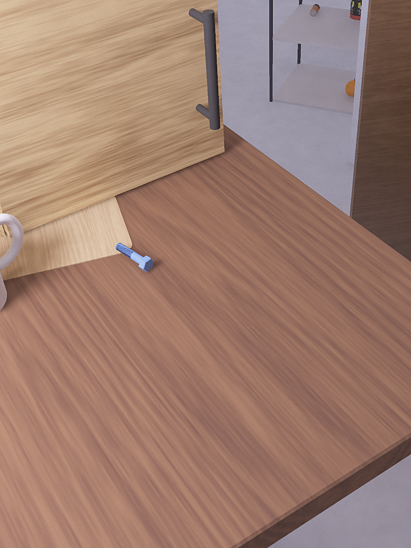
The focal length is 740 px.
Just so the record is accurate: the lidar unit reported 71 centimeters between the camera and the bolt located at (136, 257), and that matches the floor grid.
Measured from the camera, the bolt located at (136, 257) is 71 centimeters away.
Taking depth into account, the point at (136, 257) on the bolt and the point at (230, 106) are 216.3 centimeters apart.
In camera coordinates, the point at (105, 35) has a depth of 69 centimeters.
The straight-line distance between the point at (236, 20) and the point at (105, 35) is 284.6 centimeters.
